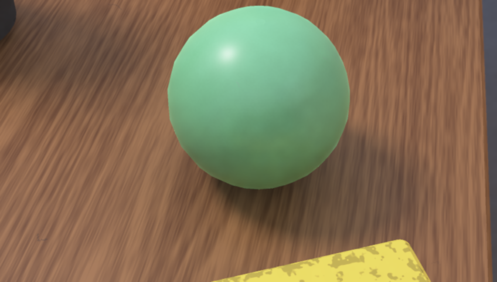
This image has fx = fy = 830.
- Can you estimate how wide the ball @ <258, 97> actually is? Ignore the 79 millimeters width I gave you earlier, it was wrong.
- 64 millimeters.
